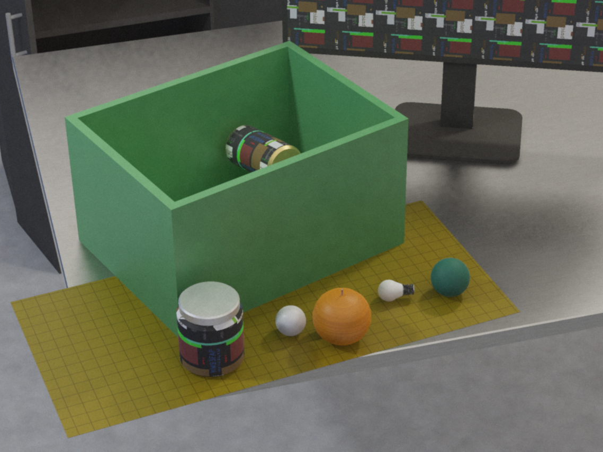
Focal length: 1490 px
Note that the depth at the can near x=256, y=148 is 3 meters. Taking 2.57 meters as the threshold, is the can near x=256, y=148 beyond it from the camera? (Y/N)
Y
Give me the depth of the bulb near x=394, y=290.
Approx. 2.82 meters
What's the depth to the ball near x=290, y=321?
Approx. 2.72 meters
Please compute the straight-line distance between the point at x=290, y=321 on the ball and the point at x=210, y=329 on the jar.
Approx. 0.19 meters
